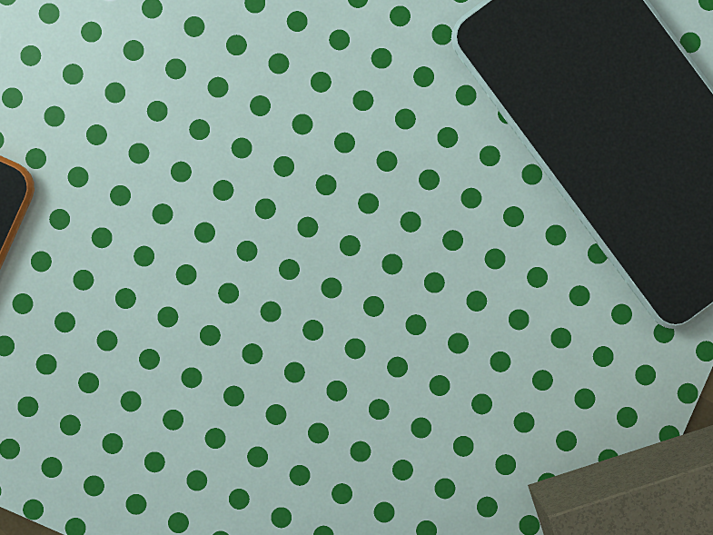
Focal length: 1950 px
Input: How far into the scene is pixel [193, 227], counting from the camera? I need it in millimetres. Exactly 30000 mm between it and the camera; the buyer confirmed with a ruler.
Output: It looks closer to 793 mm, so I'd double-check that 30000 mm.
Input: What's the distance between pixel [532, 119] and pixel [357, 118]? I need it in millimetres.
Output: Somewhere around 71 mm.
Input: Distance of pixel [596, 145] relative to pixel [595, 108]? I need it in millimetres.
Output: 15 mm or so.
